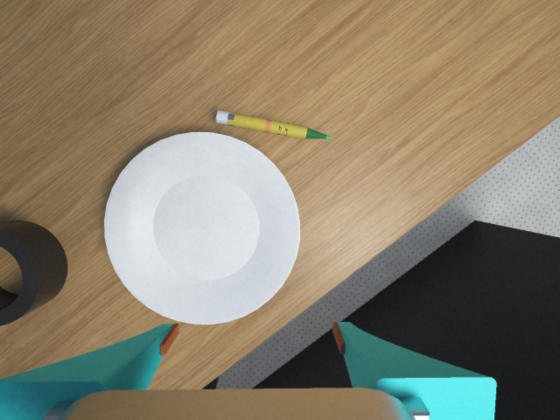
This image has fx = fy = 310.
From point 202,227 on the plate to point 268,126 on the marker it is 143 mm.
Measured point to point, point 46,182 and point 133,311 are 187 mm apart.
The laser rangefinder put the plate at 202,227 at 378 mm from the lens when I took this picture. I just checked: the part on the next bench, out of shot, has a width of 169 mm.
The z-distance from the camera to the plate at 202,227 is 378 mm.
